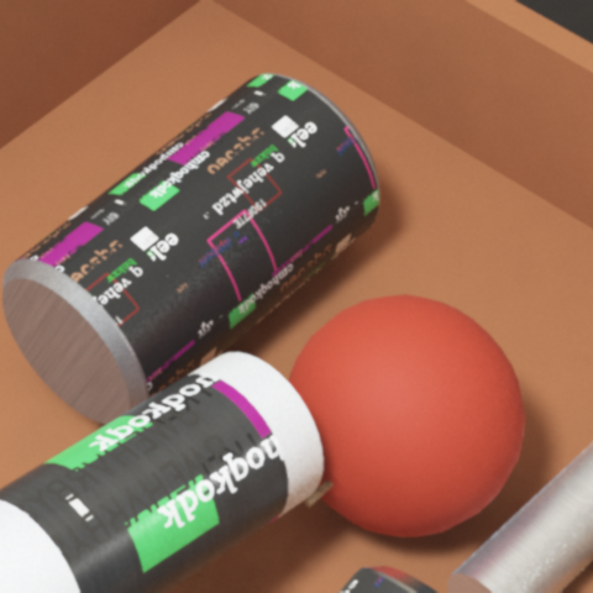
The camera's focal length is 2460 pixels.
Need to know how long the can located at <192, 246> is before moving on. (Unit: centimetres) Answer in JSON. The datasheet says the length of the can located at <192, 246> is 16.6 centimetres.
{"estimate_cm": 16.6}
